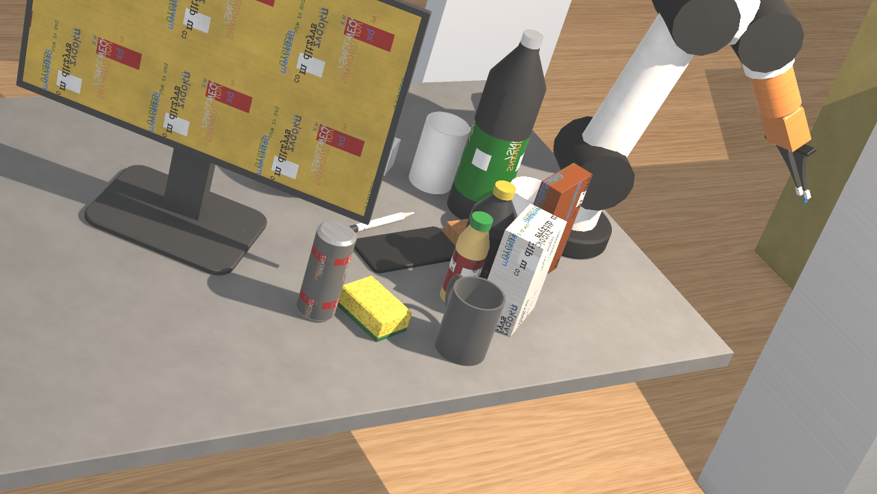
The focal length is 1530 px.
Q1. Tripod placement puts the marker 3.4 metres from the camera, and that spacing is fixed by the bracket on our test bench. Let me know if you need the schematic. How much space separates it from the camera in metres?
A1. 3.4 metres

